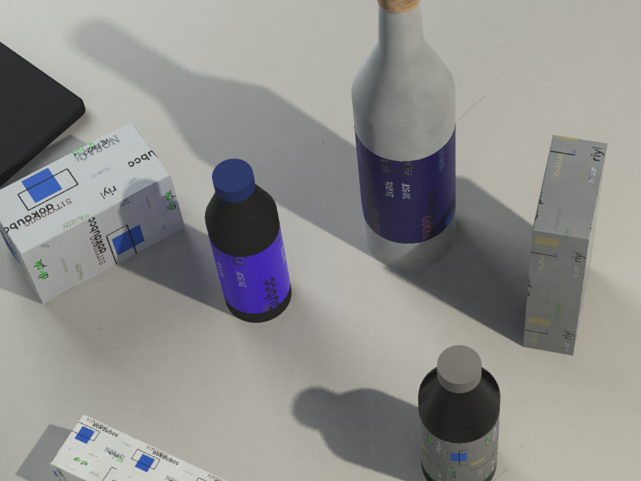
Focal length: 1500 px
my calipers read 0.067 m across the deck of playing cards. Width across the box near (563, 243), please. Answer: About 0.043 m.
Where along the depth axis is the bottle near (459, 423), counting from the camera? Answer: About 1.031 m.
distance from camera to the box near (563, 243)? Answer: About 1.055 m.
